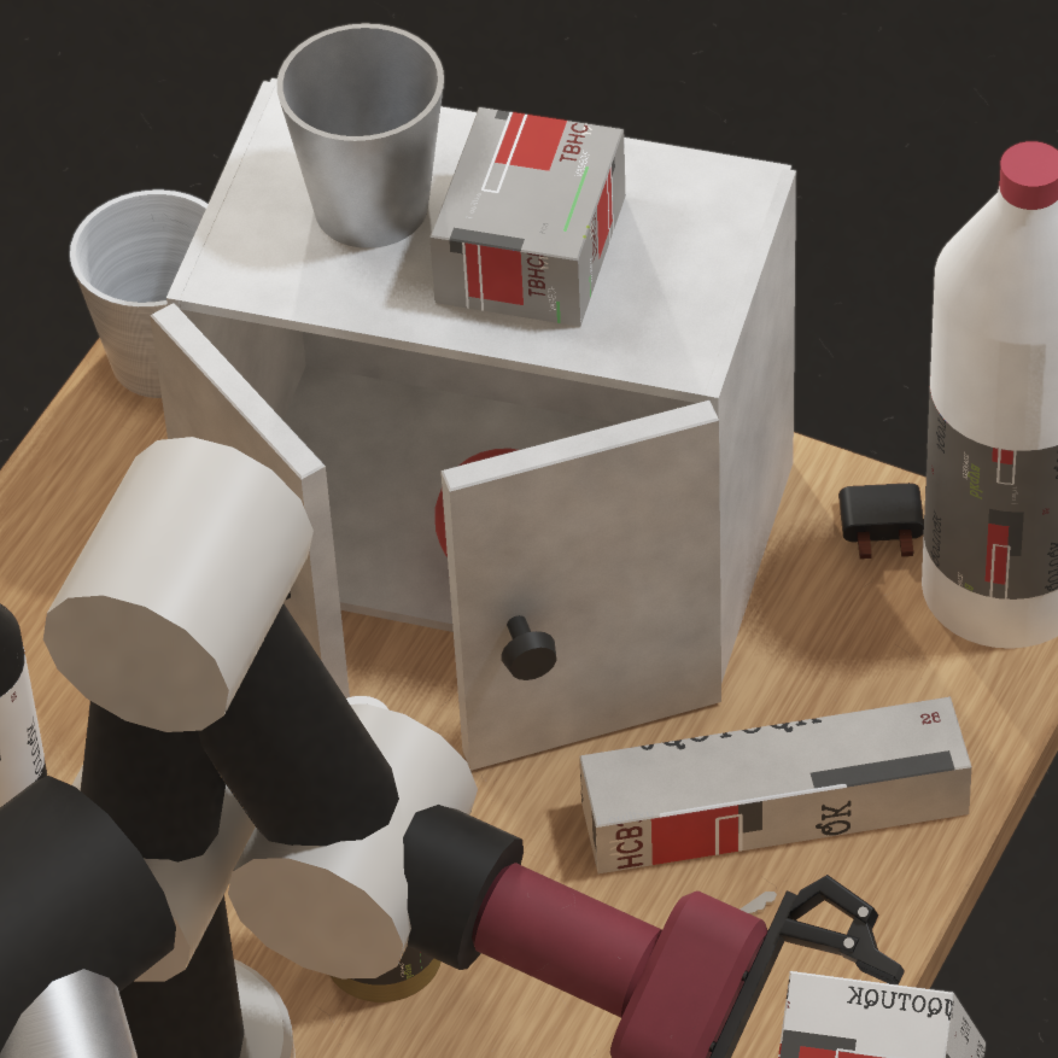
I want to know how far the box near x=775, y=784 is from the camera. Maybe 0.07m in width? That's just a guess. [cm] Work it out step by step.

Actual size ≈ 5.9 cm
Edges: (767, 726), (785, 842)
Apparent size = √((785 - 767)² + (842 - 726)²) = 117 px
Focal length ≈ 4660 px
Depth = focal length × actual size / apparent size = 4660 × 5.9 / 117 = 235.0 cm
